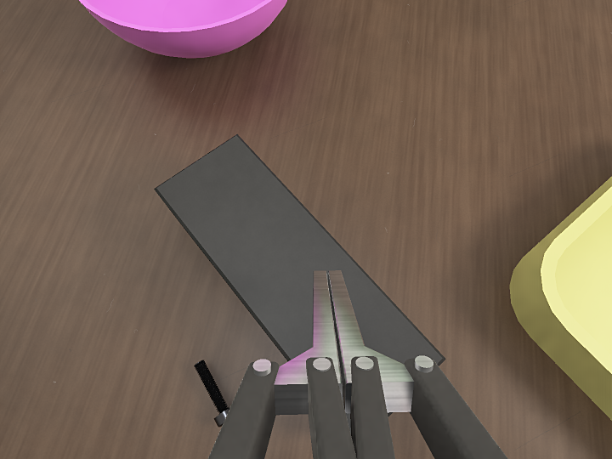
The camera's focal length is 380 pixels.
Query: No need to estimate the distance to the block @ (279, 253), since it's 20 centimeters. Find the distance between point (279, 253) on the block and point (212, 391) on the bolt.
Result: Roughly 9 centimeters
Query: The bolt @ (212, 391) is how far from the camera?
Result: Roughly 21 centimeters
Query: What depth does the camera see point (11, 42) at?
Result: Roughly 32 centimeters
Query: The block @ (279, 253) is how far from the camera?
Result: 20 centimeters
